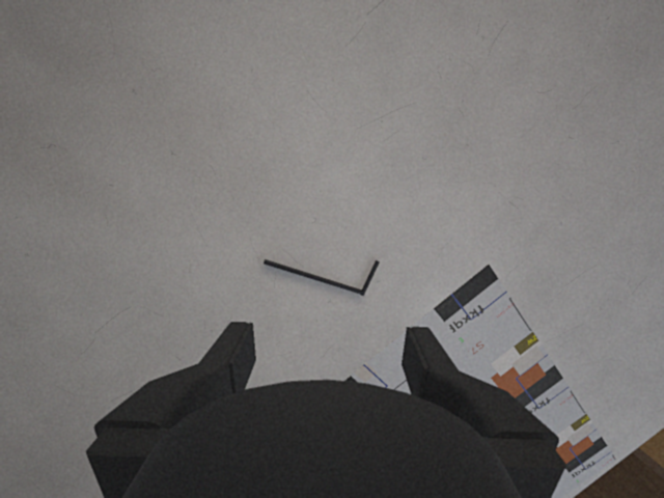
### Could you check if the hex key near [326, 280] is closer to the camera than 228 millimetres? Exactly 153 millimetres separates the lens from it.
Yes.

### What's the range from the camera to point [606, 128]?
155 millimetres.

